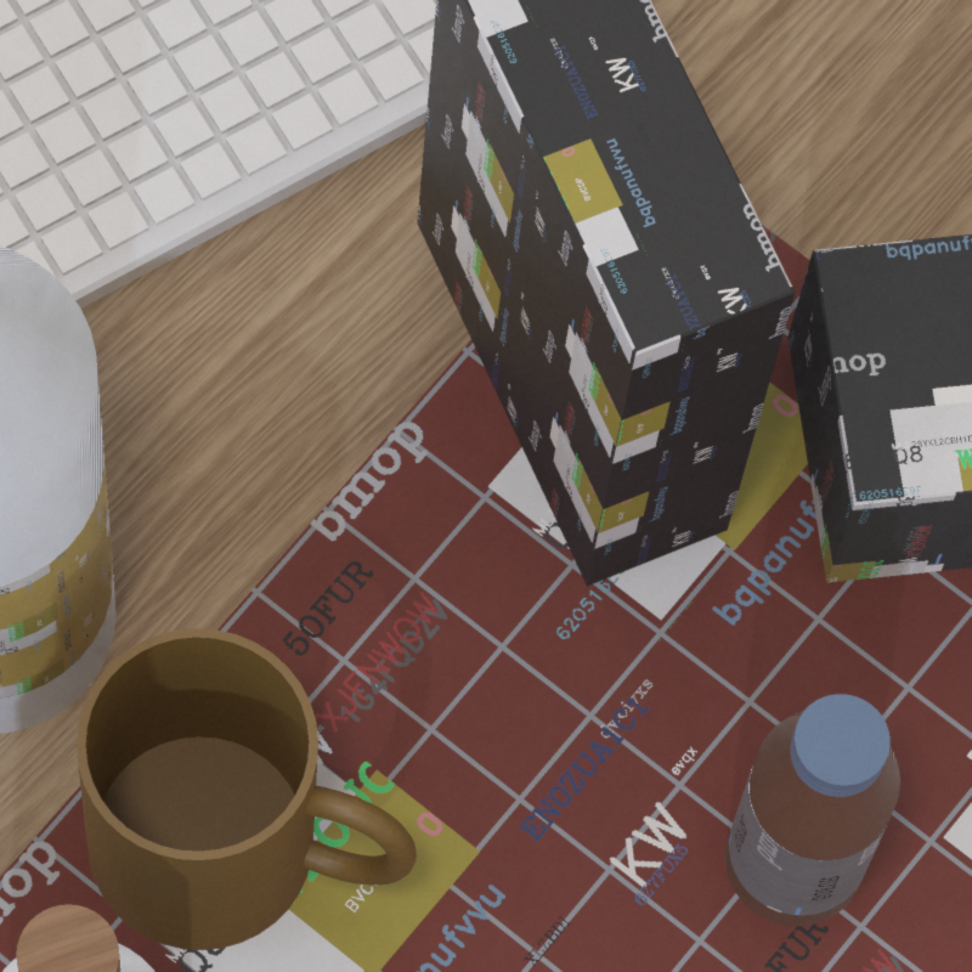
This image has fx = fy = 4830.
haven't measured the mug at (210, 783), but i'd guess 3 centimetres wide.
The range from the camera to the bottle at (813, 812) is 154 centimetres.
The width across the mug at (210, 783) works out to 8 centimetres.
